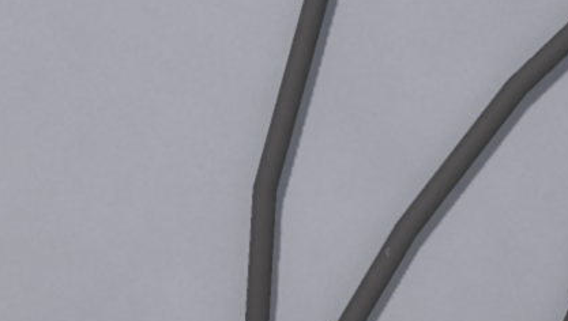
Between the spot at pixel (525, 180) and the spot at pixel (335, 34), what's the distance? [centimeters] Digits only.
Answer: 3.5
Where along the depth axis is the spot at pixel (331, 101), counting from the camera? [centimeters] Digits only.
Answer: 14
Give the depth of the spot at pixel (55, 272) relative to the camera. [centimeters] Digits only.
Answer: 13.1
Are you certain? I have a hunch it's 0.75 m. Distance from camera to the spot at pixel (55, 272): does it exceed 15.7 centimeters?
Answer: No
